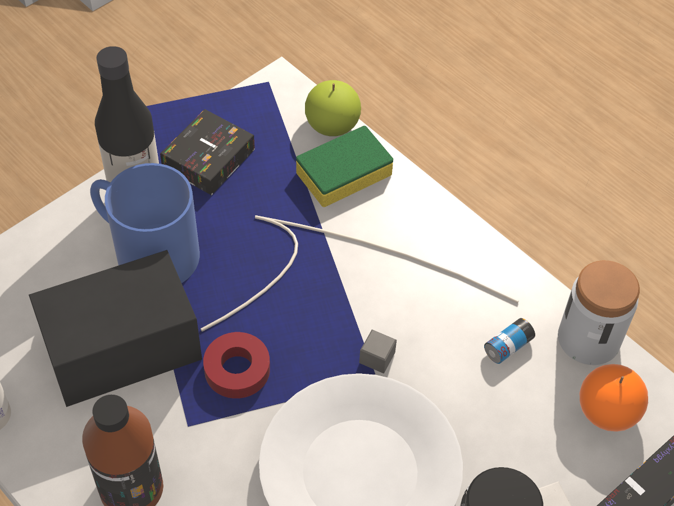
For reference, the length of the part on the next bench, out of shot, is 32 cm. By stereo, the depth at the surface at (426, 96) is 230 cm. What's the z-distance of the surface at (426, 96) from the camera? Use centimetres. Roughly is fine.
230
